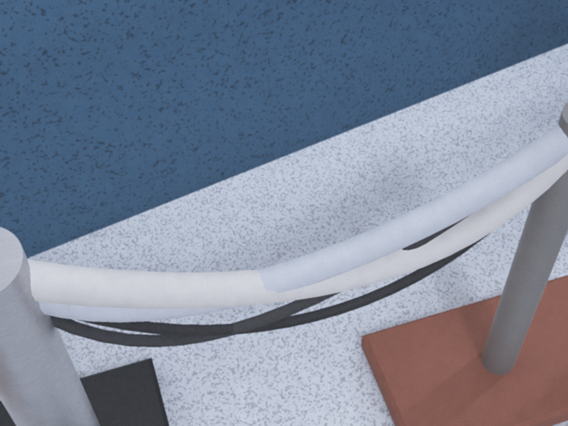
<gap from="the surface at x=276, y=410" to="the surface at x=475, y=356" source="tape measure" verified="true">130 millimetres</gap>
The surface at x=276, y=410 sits 555 millimetres from the camera.
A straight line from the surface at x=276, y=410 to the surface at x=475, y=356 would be 130 millimetres long.
